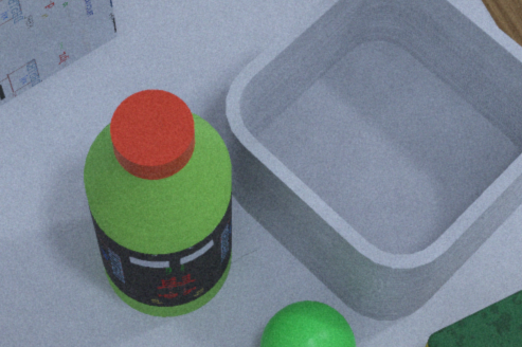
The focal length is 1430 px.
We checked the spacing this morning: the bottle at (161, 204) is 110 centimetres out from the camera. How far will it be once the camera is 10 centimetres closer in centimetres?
Going by the figure you gave, it's 100 centimetres.
